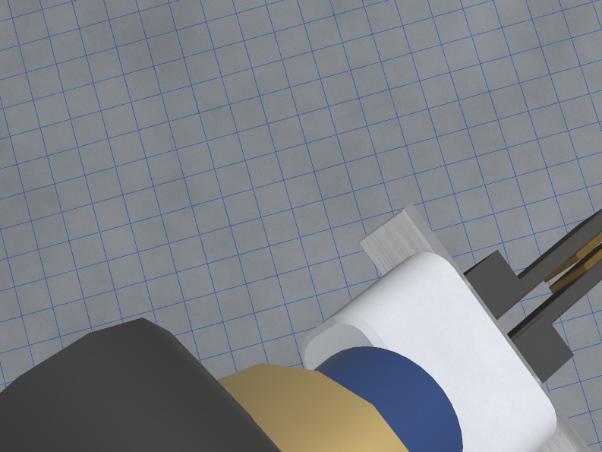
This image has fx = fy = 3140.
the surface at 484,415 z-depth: 873 millimetres.
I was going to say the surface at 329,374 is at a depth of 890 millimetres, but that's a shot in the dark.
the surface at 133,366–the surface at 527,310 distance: 614 millimetres.
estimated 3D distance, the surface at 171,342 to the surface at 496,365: 138 millimetres.
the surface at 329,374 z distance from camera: 840 millimetres.
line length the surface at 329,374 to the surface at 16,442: 126 millimetres.
